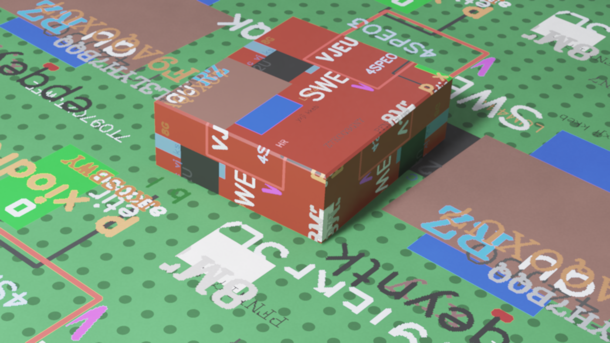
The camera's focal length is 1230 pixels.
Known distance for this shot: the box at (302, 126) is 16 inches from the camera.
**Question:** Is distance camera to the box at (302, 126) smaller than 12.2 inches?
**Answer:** no

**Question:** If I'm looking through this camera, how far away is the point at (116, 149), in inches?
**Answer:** ~17.3 inches

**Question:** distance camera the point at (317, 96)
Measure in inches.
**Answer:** ~16.6 inches

